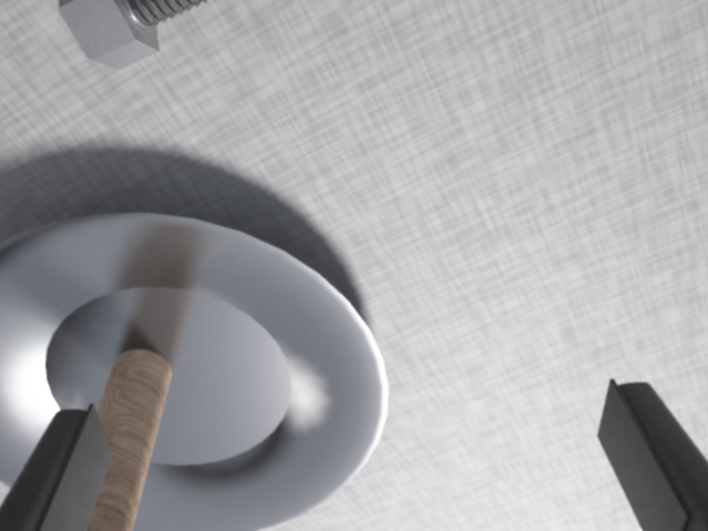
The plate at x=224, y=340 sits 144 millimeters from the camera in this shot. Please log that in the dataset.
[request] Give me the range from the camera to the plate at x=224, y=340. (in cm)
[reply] 14.4 centimeters
